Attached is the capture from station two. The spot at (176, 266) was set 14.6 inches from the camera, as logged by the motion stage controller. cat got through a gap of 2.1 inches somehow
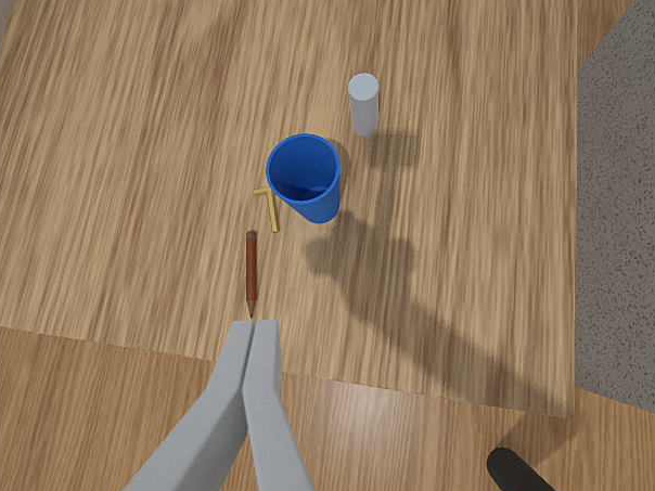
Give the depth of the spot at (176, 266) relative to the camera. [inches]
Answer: 14.6 inches
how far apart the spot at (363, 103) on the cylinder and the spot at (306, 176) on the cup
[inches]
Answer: 3.2 inches
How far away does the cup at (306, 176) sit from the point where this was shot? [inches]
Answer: 13.4 inches
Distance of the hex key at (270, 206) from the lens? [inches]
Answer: 14.3 inches
